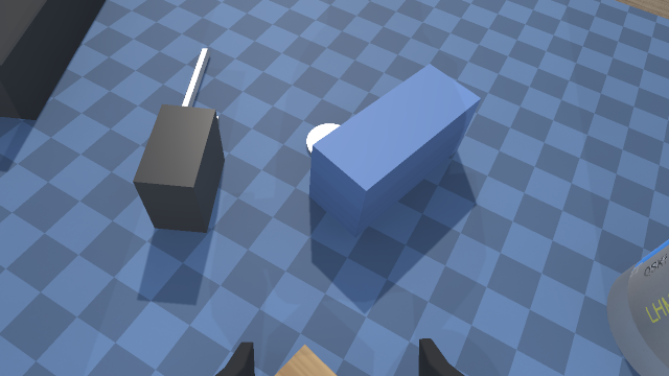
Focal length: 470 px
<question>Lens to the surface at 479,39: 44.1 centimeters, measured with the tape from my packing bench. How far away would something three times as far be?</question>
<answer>132.3 centimeters.</answer>
